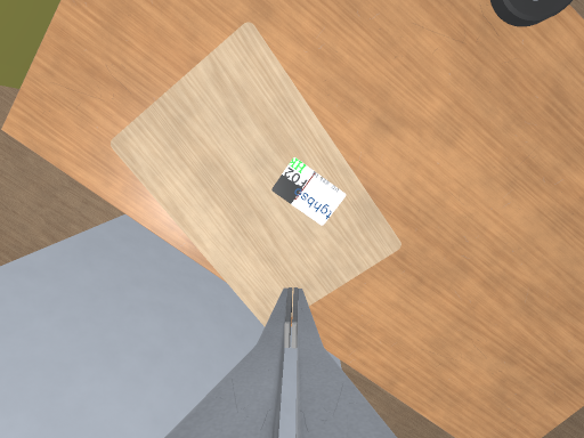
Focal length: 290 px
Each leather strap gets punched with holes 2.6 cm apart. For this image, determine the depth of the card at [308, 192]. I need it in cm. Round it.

About 39 cm from the camera.

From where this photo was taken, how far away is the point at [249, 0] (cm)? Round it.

It's about 34 cm away.

